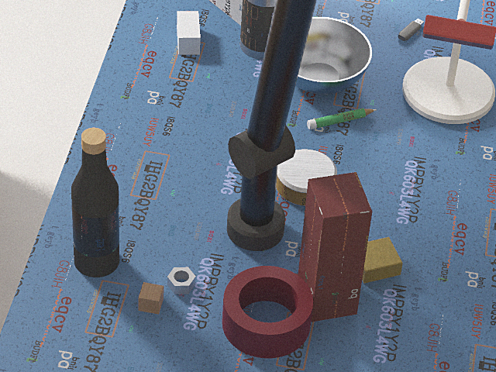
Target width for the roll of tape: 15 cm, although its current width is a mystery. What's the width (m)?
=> Approx. 0.11m
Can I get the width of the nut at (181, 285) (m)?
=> Approx. 0.04m
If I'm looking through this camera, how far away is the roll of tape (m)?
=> Approx. 2.06m
